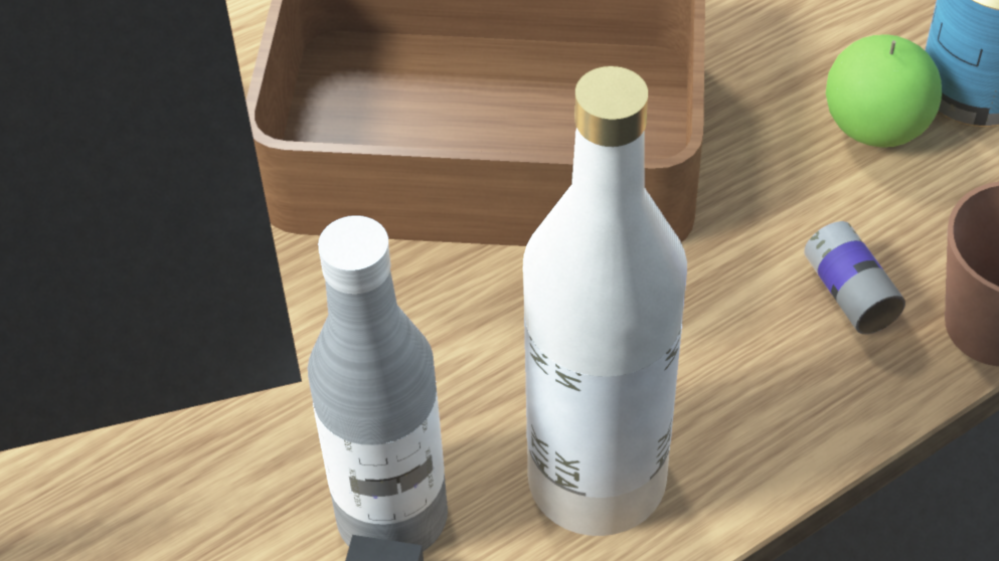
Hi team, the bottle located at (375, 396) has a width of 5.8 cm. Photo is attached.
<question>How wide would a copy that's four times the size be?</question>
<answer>23.2 cm</answer>
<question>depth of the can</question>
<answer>about 103.6 cm</answer>
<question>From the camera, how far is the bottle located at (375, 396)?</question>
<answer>about 79.2 cm</answer>
